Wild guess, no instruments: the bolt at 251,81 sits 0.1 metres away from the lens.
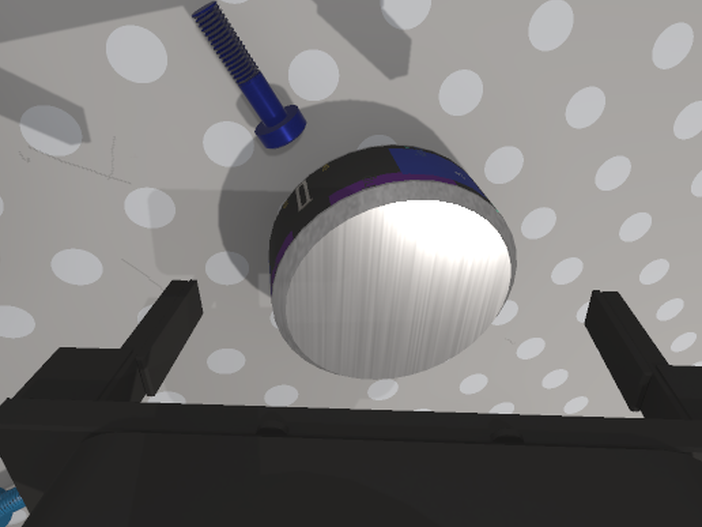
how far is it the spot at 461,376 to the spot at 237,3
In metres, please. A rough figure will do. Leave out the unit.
0.19
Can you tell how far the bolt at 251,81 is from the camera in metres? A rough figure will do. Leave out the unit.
0.14
